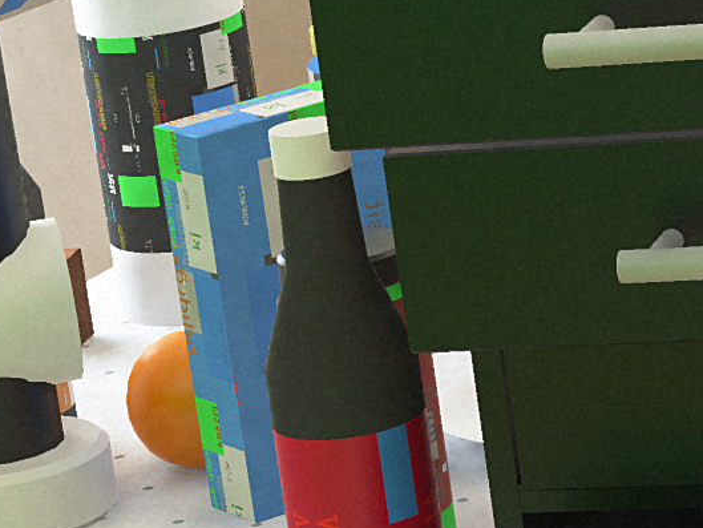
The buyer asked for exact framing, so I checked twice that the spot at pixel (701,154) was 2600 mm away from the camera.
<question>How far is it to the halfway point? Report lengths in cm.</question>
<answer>Going by the figure you gave, it's 130 centimetres.</answer>
